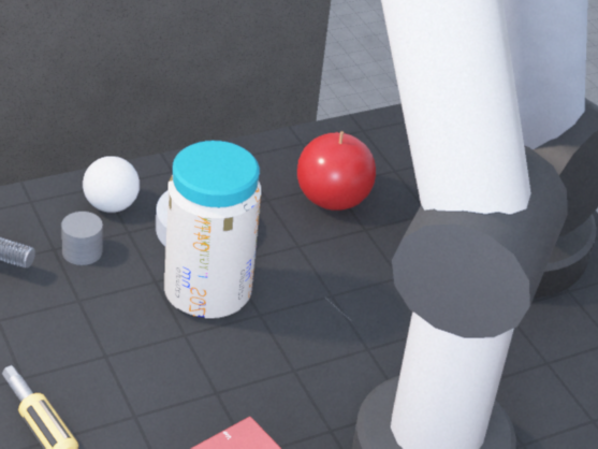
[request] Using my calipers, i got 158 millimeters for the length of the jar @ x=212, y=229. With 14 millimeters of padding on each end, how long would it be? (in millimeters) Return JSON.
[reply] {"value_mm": 186}
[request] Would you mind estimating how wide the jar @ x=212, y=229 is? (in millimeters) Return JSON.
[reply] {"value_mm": 77}
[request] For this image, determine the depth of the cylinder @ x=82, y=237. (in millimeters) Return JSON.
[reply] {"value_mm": 1225}
